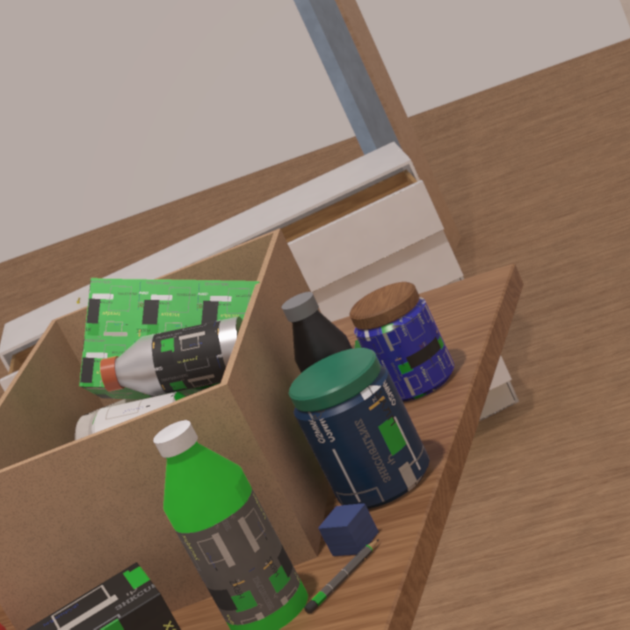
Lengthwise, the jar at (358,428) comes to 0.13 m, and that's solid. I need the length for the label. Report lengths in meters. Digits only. 0.13
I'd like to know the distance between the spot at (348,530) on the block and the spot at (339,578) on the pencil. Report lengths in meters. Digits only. 0.04
